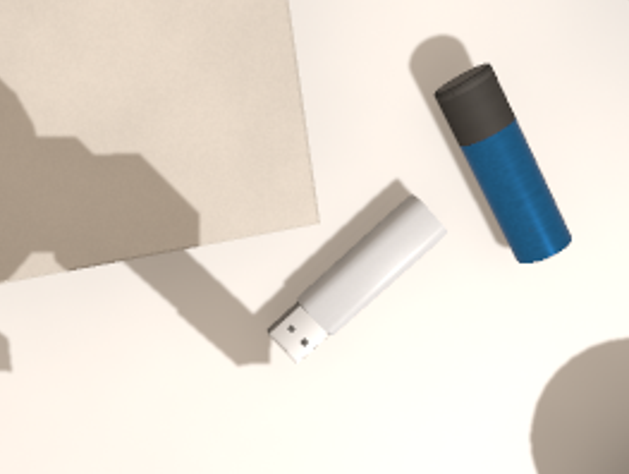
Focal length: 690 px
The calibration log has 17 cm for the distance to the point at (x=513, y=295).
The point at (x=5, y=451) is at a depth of 15.5 cm.
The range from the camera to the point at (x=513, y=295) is 17 cm.
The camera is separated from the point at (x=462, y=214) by 16.5 cm.
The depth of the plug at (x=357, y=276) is 15.5 cm.
